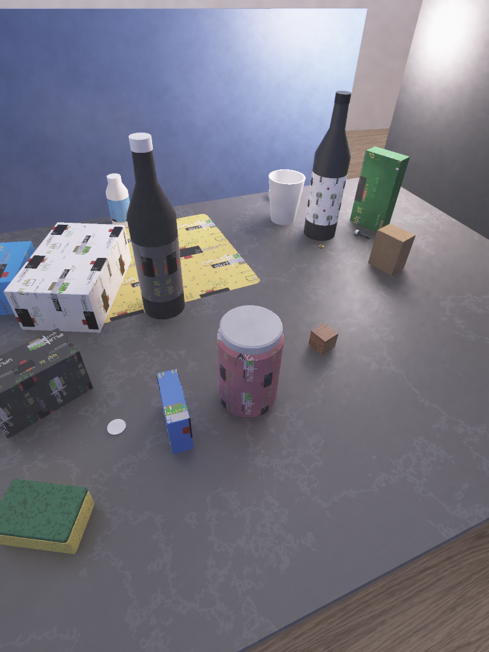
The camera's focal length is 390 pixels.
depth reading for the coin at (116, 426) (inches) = 21.3
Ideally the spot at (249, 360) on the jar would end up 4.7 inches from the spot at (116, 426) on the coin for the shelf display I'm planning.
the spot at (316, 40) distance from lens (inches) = 45.4
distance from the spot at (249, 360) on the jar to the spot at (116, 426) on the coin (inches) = 8.6
